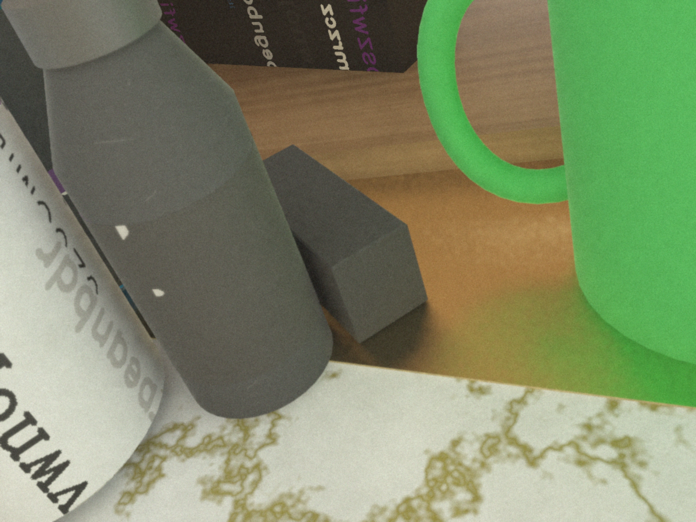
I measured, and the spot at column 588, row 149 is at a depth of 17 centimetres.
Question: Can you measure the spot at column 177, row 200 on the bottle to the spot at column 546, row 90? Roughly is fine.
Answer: Straight line: 17 centimetres.

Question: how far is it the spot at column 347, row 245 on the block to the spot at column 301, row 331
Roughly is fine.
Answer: Straight line: 3 centimetres.

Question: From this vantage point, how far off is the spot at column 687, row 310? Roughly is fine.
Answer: 17 centimetres from the camera.

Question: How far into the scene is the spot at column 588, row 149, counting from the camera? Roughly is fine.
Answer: 17 centimetres, going by the figure you gave.

